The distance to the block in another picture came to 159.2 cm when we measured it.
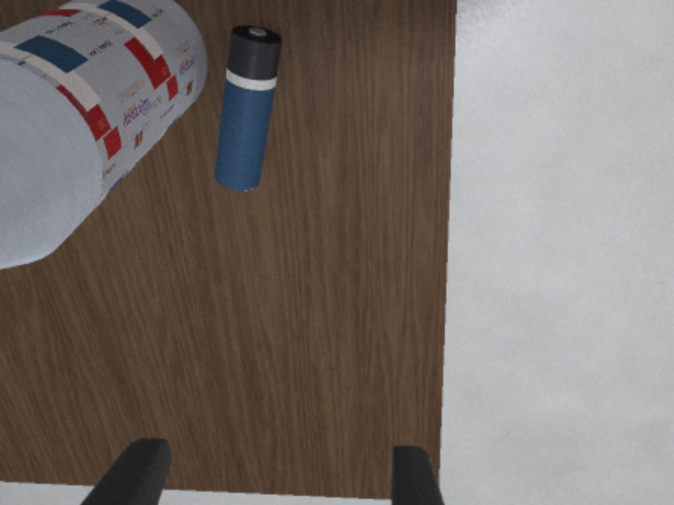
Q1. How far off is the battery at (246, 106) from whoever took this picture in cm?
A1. 26.9 cm.

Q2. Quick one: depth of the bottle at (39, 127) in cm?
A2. Somewhere near 17.4 cm.

